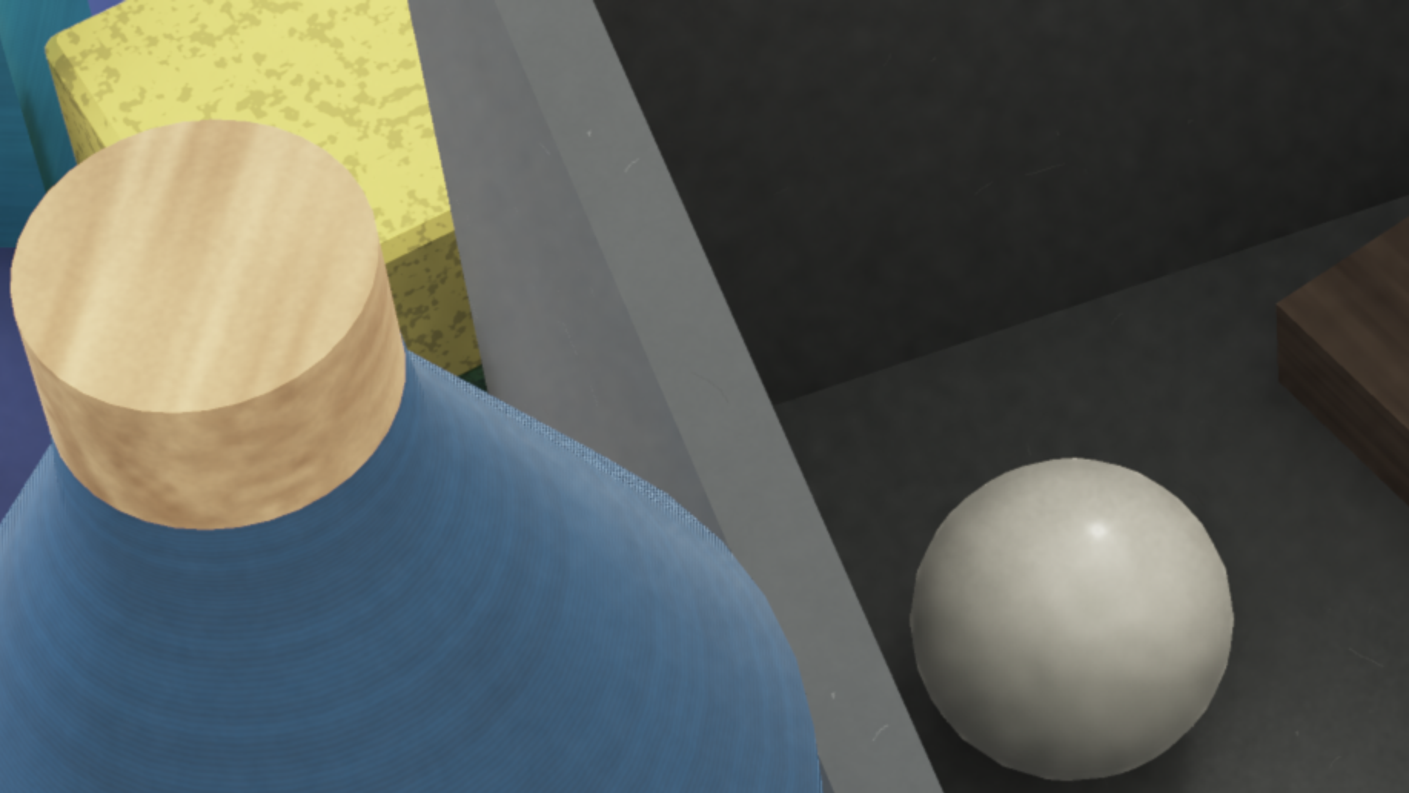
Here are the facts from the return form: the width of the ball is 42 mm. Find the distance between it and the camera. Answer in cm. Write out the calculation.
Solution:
Actual size = 4.2 cm, as given
Edge pixels: (912, 640), (1229, 598)
Size in pixels = √((1229 - 912)² + (640 - 598)²) = 320 px
Focal length ≈ 6070 px
Distance = focal length · actual size / size in pixels = 6070 · 4.2 / 320 = 79.7 cm
